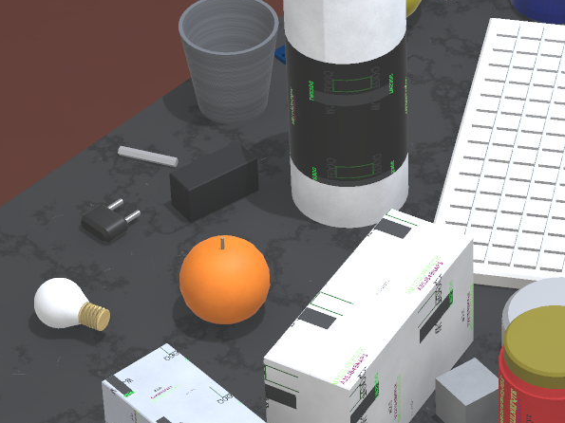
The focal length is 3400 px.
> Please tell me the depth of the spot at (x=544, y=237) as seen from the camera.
Looks like 2.49m.
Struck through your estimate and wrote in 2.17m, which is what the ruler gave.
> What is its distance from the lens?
From what you told me, 2.17m.
